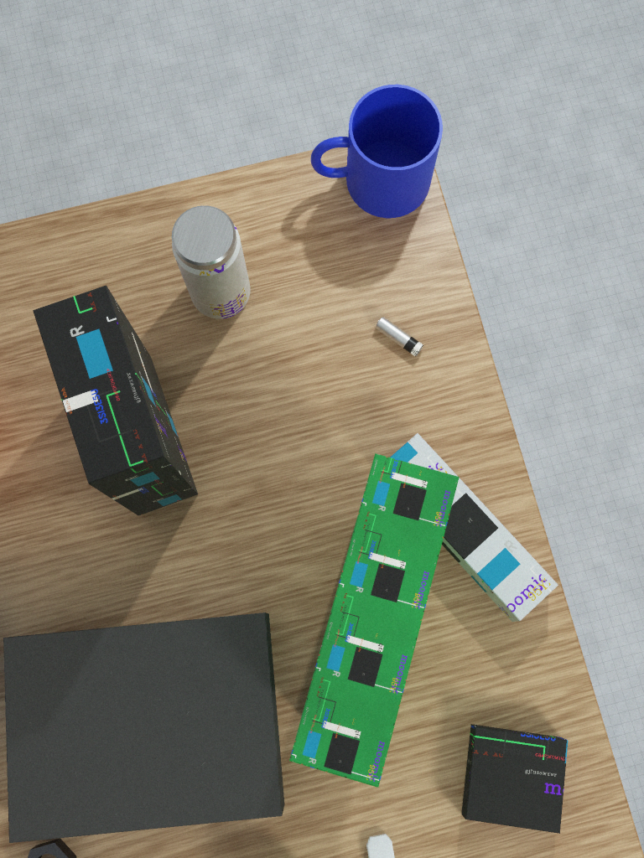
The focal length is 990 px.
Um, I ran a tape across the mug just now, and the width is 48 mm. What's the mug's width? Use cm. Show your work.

Actual size: about 4.8 cm, as given
There's nothing to calculate: the width is 4.8 cm.
